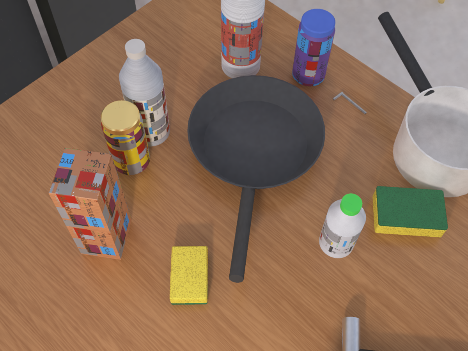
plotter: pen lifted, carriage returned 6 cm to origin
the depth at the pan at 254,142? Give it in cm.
106

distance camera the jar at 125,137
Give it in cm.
92

